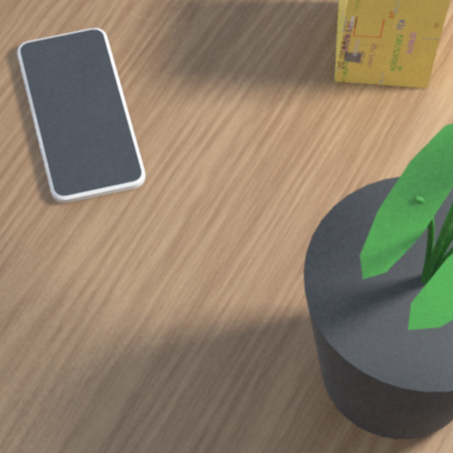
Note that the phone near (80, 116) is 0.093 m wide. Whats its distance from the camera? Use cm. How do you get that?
Physical size = 9.3 cm (as stated)
Opposite edges: (35, 126), (125, 104)
Size in pixels = √((125 − 35)² + (126 − 104)²) = 93 px
Focal length ≈ 1540 px
Depth = focal length × physical size ÷ size in pixels = 1540 × 9.3 ÷ 93 = 154.0 cm
